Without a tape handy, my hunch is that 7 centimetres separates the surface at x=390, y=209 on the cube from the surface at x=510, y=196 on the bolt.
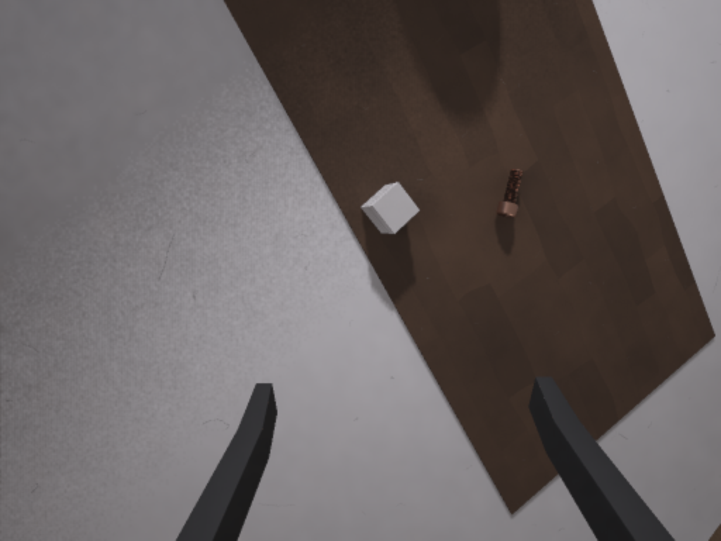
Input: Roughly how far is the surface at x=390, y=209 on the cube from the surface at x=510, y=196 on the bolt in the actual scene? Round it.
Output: 9 centimetres or so.
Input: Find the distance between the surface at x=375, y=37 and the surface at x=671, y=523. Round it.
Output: Somewhere around 44 centimetres.
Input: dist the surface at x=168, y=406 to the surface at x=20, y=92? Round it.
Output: Estimated: 17 centimetres.
